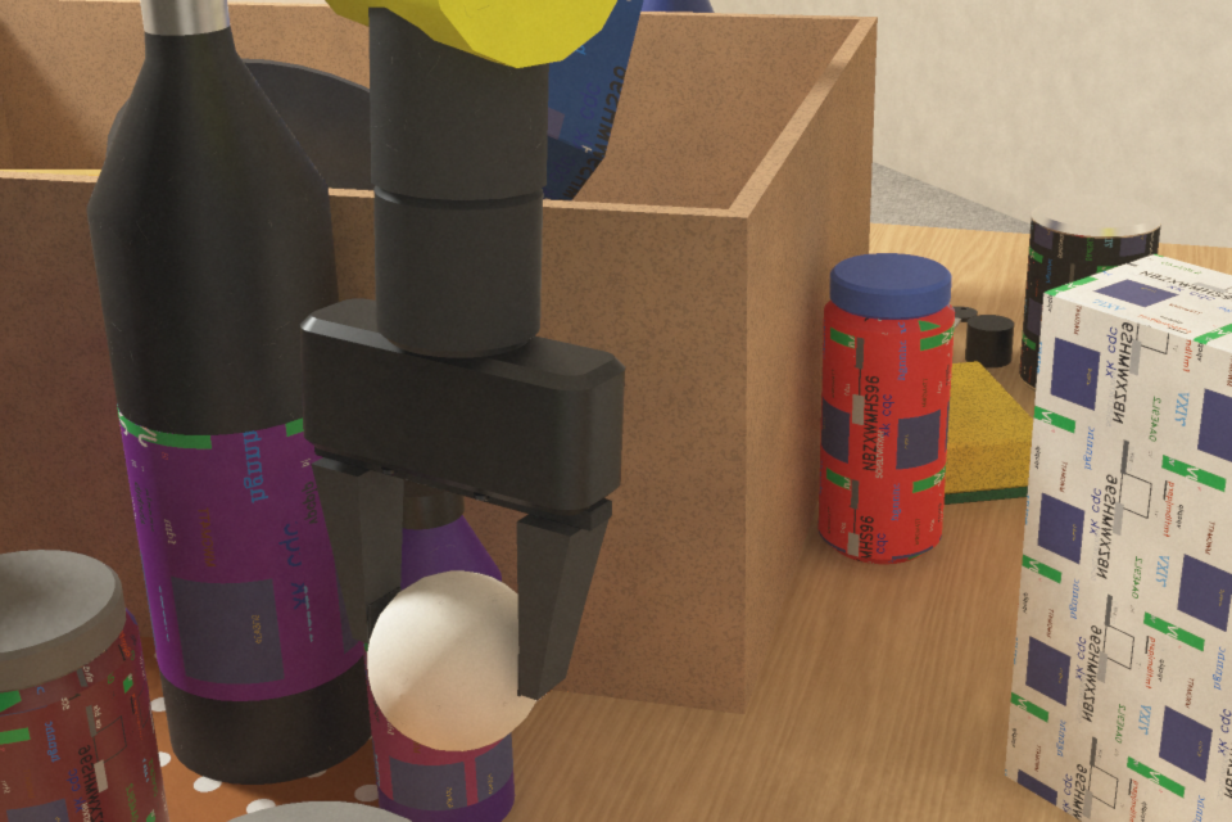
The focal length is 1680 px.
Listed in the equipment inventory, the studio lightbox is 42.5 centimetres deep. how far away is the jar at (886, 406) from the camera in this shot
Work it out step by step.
True span ≈ 6.0 cm
Opposite edges: (822, 406), (949, 410)
Apparent span = √((949 − 822)² + (410 − 406)²) = 127 px
Distance = focal length × true span / apparent span = 1680 × 6.0 / 127 = 79.4 cm
